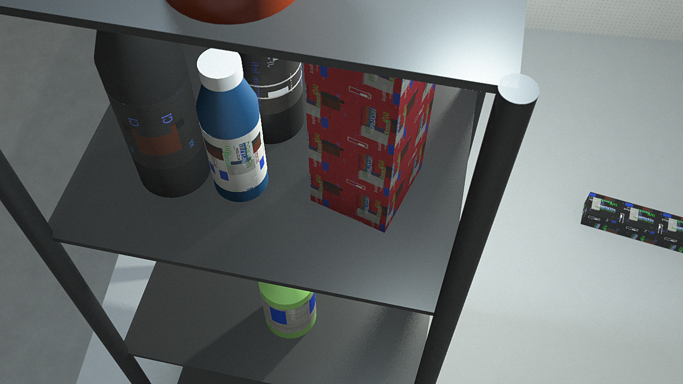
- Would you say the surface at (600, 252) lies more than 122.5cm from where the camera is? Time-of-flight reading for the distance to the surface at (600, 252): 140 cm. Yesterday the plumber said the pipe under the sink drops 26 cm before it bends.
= Yes.
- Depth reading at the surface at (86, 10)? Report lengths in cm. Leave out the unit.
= 42.8
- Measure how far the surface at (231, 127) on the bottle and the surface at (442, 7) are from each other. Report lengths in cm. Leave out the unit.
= 25.1
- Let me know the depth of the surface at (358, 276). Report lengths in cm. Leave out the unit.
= 67.2
